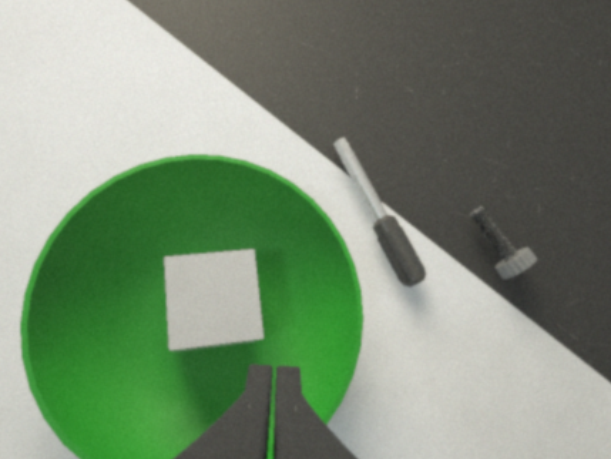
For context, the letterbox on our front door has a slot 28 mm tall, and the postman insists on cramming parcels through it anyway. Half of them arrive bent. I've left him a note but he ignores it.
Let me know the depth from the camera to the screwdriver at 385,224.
about 281 mm

